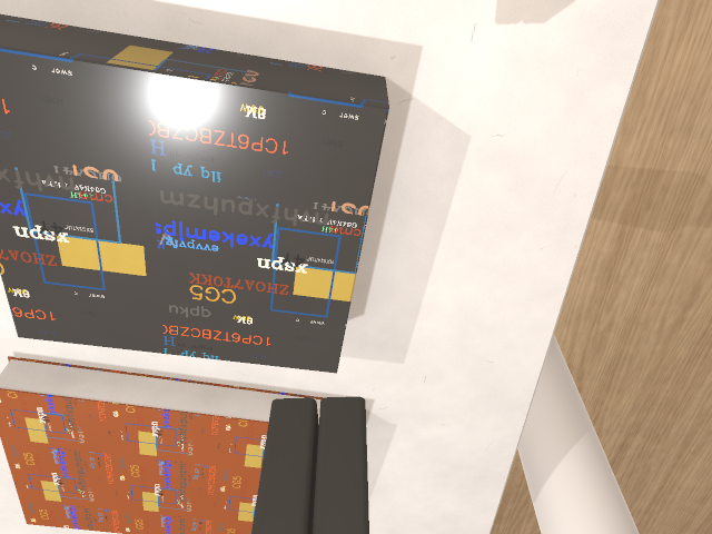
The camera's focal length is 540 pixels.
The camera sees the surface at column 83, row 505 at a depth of 416 mm.
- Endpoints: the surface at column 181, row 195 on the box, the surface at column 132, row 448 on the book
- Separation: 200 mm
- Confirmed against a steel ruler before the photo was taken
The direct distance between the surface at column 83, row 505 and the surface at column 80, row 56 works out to 319 mm.
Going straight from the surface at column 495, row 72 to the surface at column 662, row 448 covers 1757 mm.
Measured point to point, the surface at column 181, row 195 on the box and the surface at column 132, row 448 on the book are 200 mm apart.
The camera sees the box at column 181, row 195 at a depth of 220 mm.
